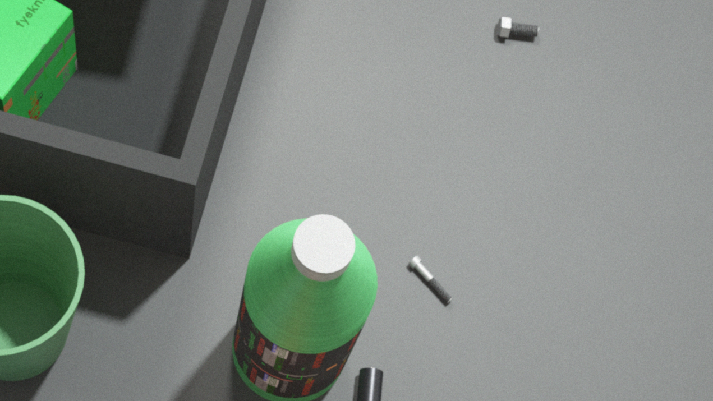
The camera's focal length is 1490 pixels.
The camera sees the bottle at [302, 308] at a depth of 0.747 metres.
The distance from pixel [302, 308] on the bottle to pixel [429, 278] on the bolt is 0.183 metres.
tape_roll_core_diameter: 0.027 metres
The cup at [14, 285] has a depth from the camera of 0.88 metres.
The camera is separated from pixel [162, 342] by 0.883 metres.
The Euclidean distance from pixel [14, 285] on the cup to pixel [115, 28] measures 0.182 metres.
